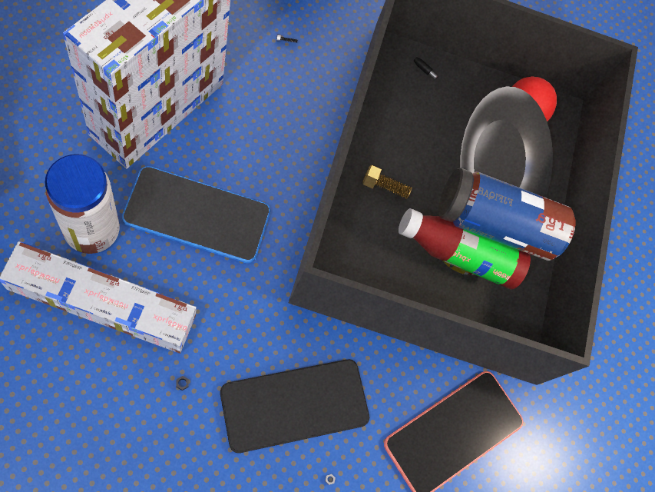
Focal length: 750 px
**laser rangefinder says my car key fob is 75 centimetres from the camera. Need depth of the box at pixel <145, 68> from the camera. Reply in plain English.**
The depth is 72.3 centimetres.

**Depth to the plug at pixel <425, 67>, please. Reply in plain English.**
Looks like 96.8 centimetres.

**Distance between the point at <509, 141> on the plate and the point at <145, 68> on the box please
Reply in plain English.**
Estimated: 42.5 centimetres.

